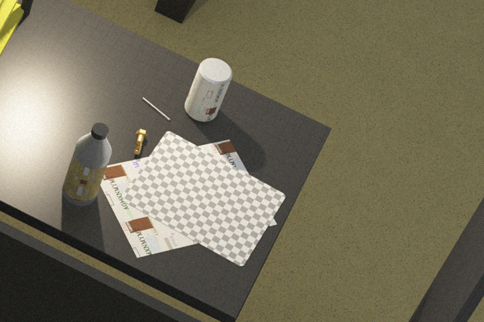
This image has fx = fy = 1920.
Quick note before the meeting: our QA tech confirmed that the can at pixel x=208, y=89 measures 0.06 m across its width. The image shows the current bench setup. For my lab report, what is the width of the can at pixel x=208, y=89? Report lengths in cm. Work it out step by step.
Real span ≈ 6.0 cm (as stated)
There's nothing to calculate: the width is 6.0 cm.
